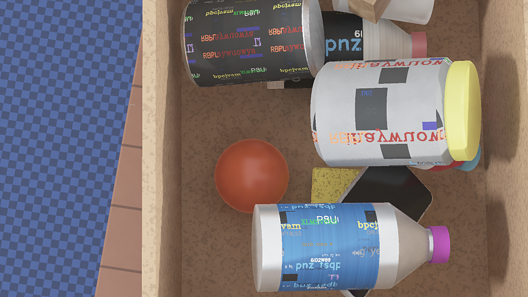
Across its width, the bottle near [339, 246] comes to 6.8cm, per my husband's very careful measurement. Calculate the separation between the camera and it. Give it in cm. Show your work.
Physical size = 6.8 cm (given)
Opposite edges: (350, 202), (351, 289)
Size in pixels = sqrt((351 - 350)**2 + (289 - 202)**2) = 87 px
Focal length ~ 1240 px
Depth = focal length * physical size / size in pixels = 1240 * 6.8 / 87 = 96.9 cm
